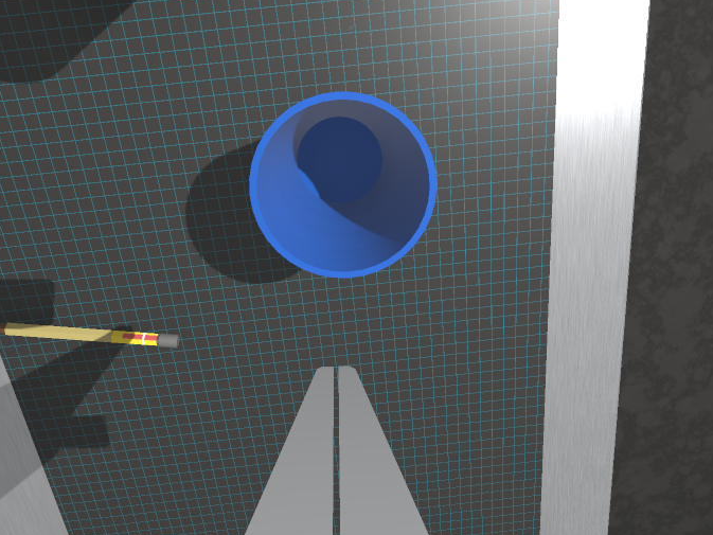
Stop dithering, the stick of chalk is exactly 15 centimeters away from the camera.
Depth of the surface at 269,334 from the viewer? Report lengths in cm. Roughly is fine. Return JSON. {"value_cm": 34}
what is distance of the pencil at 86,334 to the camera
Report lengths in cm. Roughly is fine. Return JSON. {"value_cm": 32}
